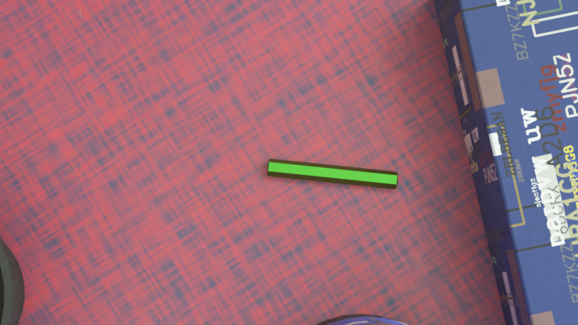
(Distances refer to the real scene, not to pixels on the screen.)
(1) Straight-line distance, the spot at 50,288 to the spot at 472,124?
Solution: About 197 millimetres, straight-line.
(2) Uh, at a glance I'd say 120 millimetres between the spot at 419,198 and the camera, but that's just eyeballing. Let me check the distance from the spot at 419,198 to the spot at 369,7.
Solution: Roughly 89 millimetres in a straight line.
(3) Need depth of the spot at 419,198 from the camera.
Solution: I'd say 517 millimetres.
